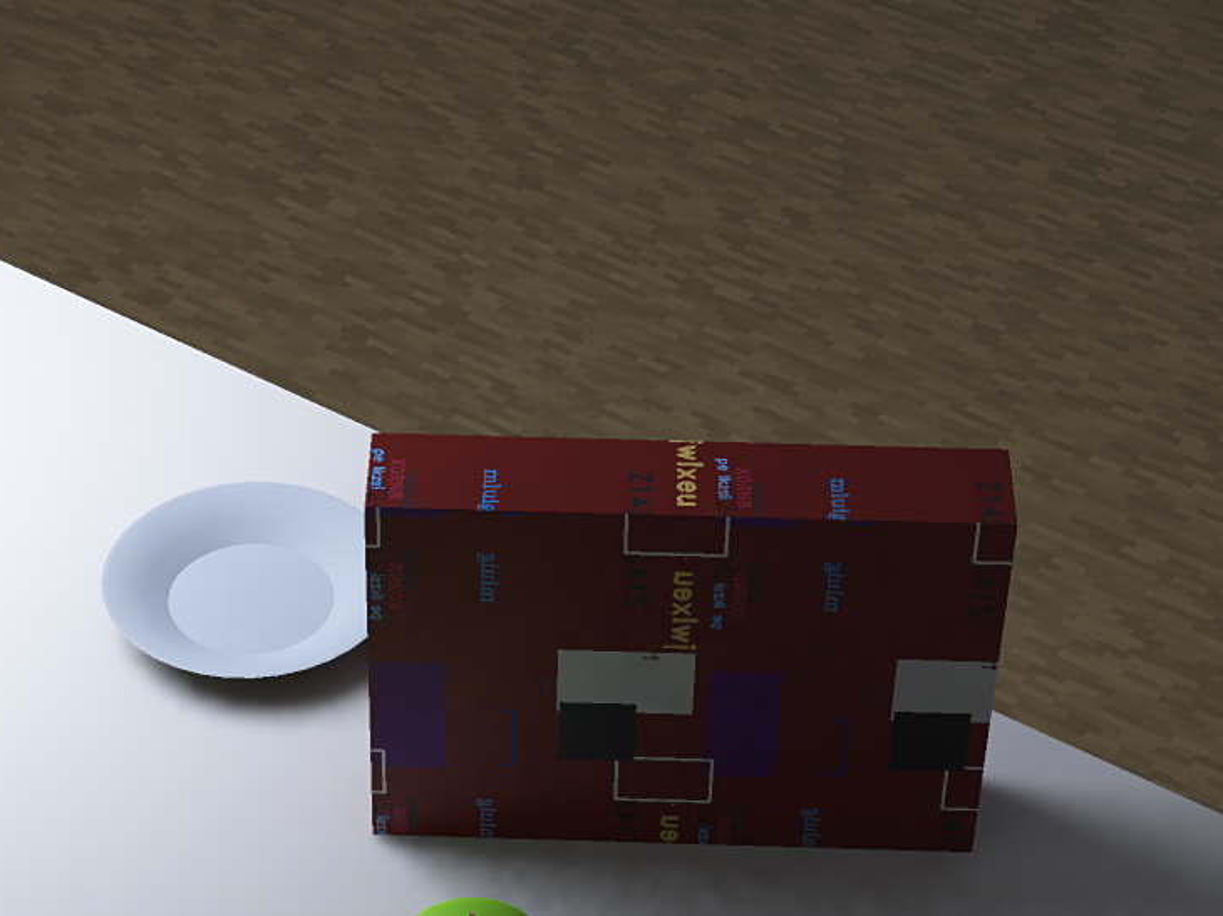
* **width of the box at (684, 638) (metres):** 0.29
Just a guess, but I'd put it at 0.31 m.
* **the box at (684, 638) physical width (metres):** 0.29
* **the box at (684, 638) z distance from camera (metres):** 1.59
